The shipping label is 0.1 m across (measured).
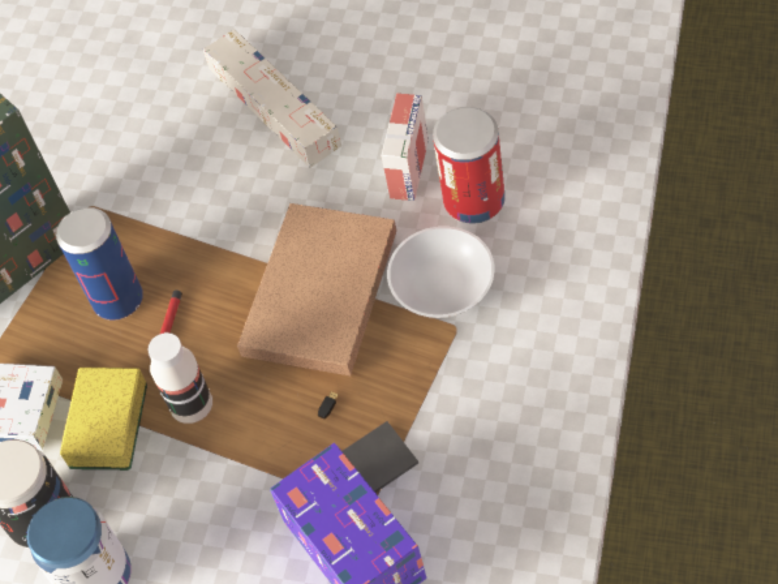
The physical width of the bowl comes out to 0.11 m.
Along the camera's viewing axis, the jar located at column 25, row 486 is 1.4 m out.
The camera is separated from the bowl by 1.62 m.
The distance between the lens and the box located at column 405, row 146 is 1.62 m.
